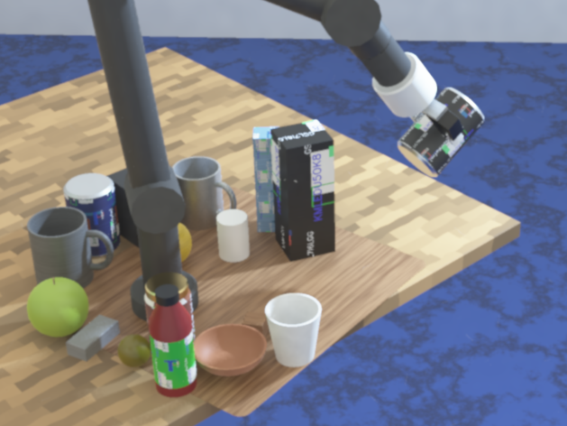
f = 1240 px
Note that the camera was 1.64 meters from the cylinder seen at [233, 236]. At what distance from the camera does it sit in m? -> 1.64m
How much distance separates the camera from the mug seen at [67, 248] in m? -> 1.58m
